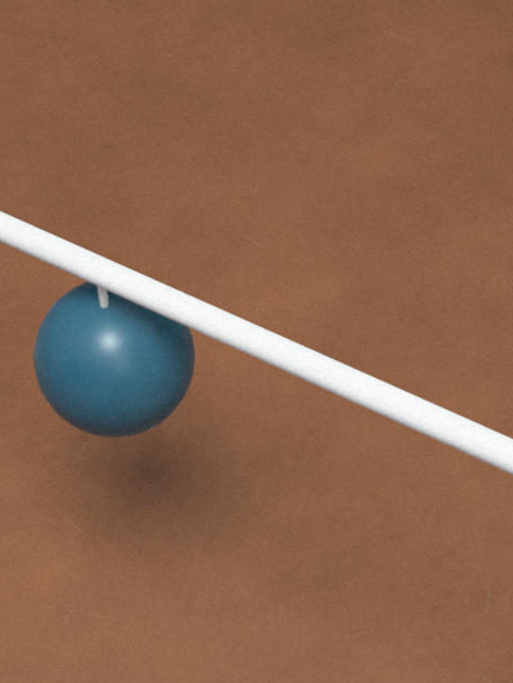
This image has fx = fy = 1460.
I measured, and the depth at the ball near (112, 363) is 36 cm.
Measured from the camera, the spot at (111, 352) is 36 cm away.
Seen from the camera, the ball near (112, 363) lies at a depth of 36 cm.
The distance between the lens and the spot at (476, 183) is 56.3 cm.
